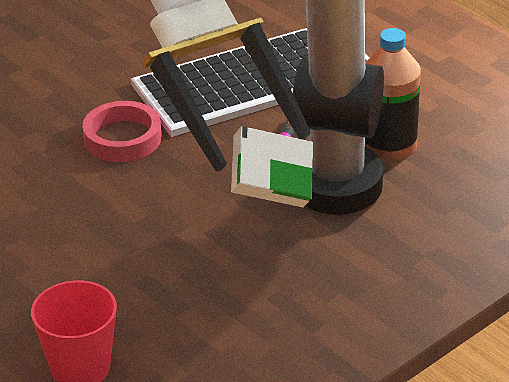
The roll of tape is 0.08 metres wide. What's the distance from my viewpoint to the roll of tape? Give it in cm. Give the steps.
Physical size = 8.0 cm (given)
Endpoints: (83, 134), (160, 128)
Apparent size = sqrt((160 - 83)^2 + (134 - 128)^2) = 77 px
Focal length: about 1690 px
Distance from the camera = focal length * physical size / apparent size = 1690 * 8.0 / 77 = 175.6 cm
